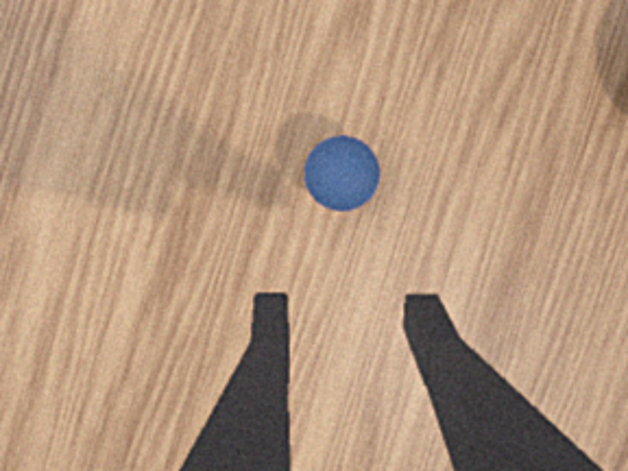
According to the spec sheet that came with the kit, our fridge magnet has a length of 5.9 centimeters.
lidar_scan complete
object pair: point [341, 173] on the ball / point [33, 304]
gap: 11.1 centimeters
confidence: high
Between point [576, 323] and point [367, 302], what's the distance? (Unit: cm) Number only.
8.4
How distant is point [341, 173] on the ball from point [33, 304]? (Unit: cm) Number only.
11.1
